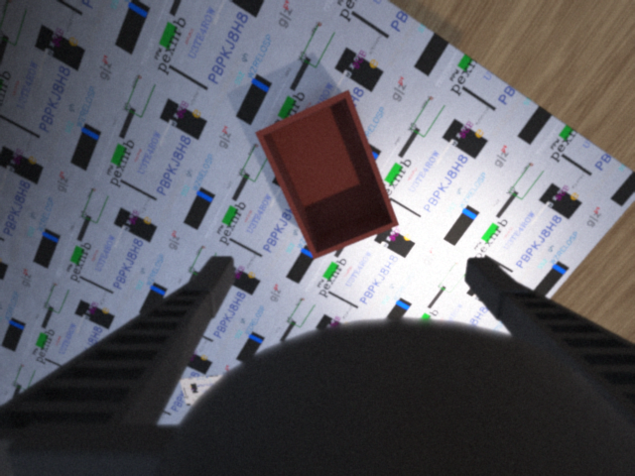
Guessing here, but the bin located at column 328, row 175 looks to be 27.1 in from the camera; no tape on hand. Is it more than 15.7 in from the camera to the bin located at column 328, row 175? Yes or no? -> Yes
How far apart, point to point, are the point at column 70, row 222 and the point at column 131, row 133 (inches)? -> Roughly 6.3 in
